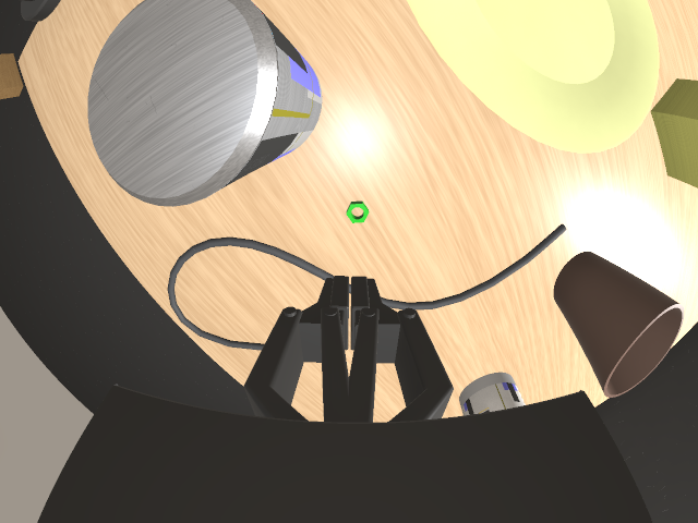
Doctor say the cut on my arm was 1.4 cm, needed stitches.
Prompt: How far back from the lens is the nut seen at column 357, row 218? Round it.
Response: 19 cm from the camera.

